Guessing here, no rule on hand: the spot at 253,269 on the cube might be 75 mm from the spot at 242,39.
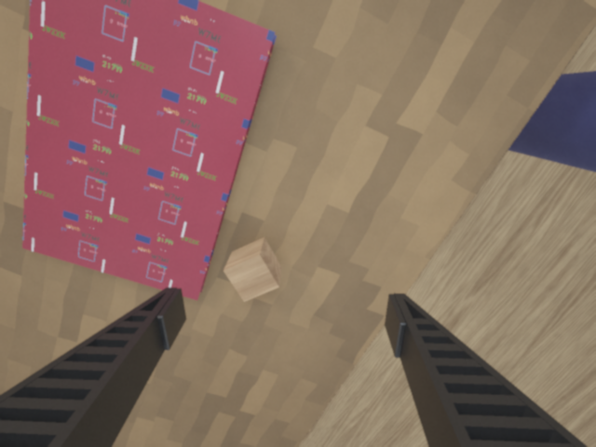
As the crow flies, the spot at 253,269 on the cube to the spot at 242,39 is 166 mm.
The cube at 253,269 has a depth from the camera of 250 mm.
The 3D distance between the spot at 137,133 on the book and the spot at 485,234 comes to 1068 mm.
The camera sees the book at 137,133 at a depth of 231 mm.
